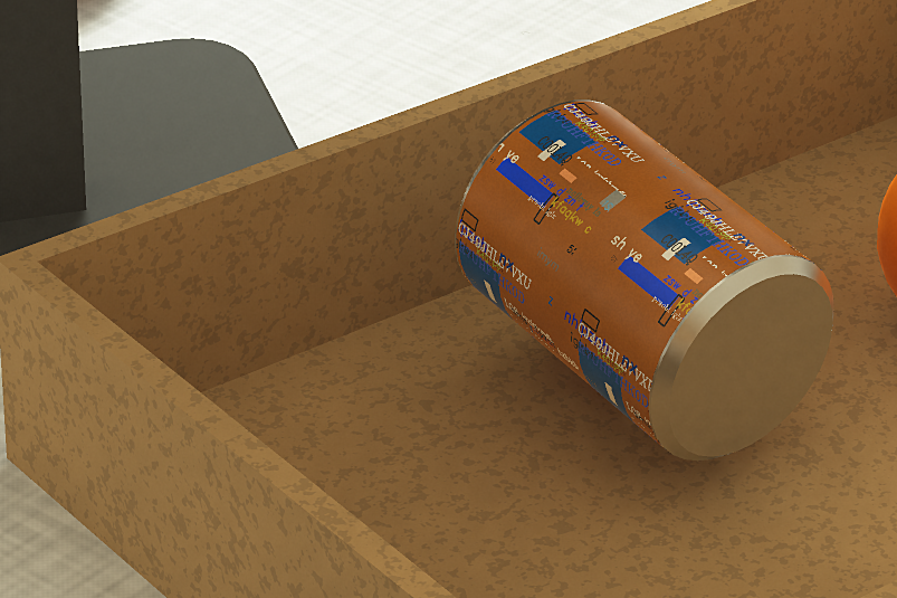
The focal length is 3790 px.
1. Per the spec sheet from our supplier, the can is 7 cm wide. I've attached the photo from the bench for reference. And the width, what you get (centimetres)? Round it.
7 cm
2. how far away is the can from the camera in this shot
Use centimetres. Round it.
approximately 112 cm
